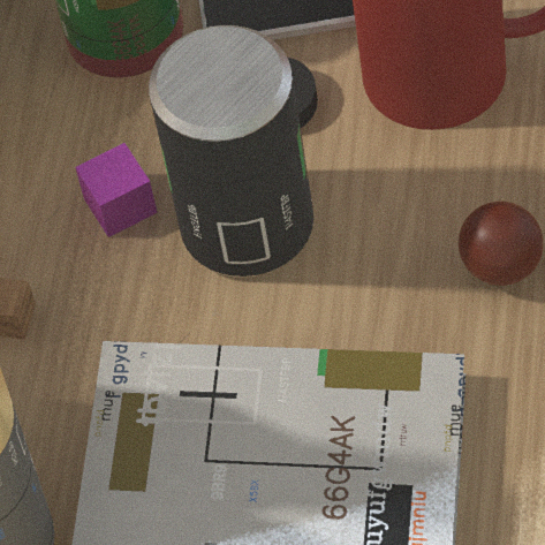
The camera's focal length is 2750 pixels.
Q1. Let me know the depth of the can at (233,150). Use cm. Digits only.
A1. 125

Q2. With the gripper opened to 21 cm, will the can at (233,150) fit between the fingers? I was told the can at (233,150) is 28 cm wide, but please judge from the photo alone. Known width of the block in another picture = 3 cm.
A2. yes

